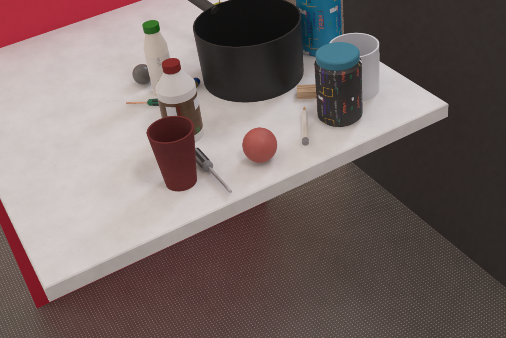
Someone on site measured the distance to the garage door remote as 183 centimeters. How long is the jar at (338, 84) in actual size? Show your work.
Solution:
Depth ≈ 121.6 cm
Edge pixels: (337, 42), (340, 126)
Size in pixels = √((340 - 337)² + (126 - 42)²) = 84 px
Focal length ≈ 730 px
True size = depth · size in pixels / focal length = 121.6 · 84 / 730 = 14.0 cm
